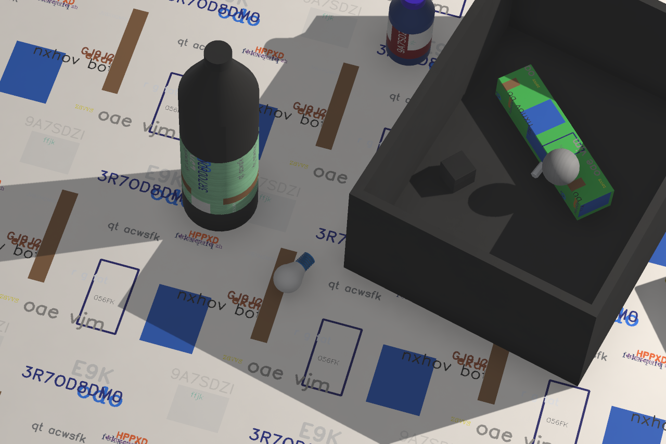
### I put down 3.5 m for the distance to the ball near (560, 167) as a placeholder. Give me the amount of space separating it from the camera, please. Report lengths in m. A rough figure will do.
2.8 m

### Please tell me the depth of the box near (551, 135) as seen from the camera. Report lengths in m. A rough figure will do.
2.9 m

